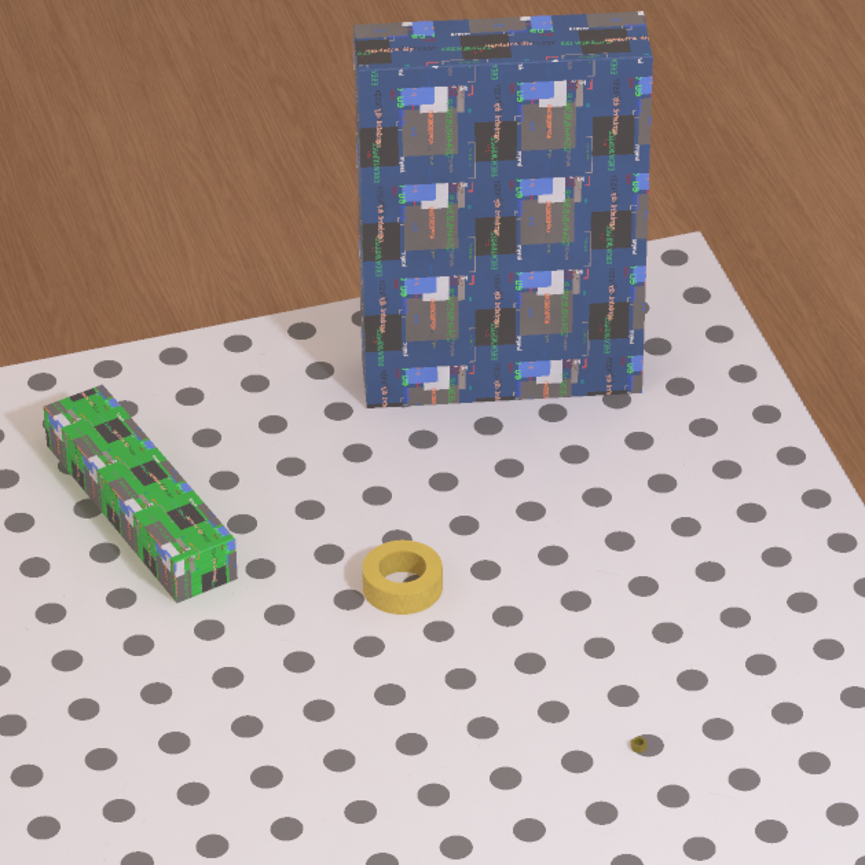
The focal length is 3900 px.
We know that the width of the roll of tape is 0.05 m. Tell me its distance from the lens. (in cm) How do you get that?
Physical size ≈ 5.0 cm (given)
Edges: (363, 577), (442, 577)
Size in pixels = 442 - 363 = 79 px
Distance = focal length · physical size / size in pixels = 3900 · 5.0 / 79 = 246.8 cm
